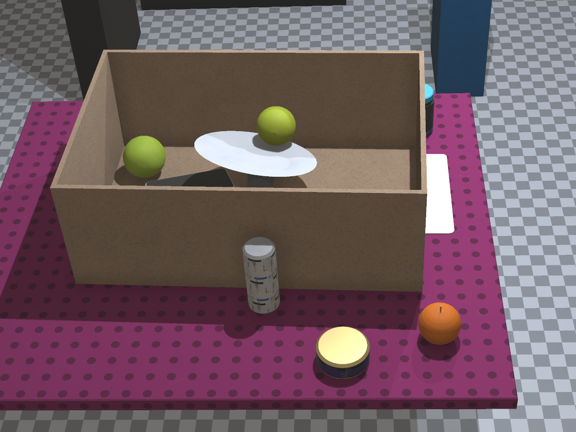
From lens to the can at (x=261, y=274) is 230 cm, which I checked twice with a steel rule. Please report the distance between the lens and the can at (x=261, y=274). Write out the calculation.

Distance ≈ 230.0 cm, as given
So the depth is 230.0 cm.
